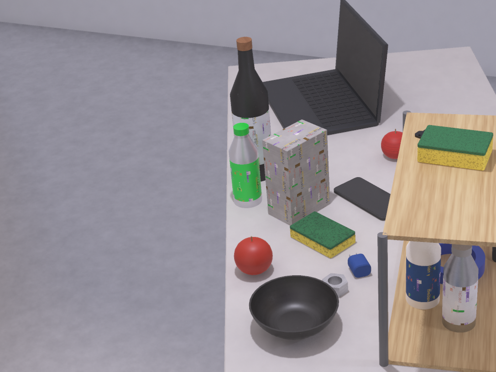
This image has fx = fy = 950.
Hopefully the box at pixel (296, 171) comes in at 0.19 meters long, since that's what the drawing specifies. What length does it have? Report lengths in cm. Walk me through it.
Distance from the camera ≈ 180.7 cm
Edges: (293, 124), (301, 218)
Apparent span = √((301 - 293)² + (218 - 124)²) = 94 px
Physical span = distance from the camera · apparent span / focal length = 180.7 · 94 / 950 = 17.9 cm
